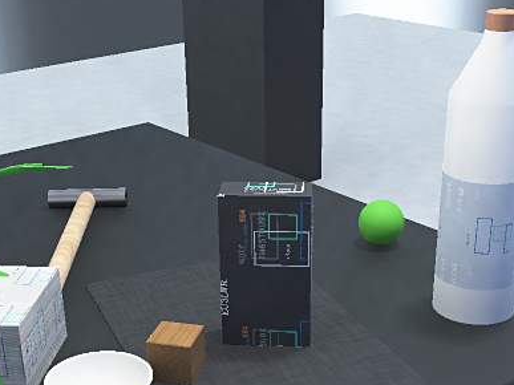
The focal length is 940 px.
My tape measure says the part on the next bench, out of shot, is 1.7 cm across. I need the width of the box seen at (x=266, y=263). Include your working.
Depth ≈ 91.4 cm
Opposite edges: (221, 264), (311, 264)
Apparent size = 311 - 221 = 90 px
True size = depth × apparent size / focal length = 91.4 × 90 / 940 = 8.8 cm
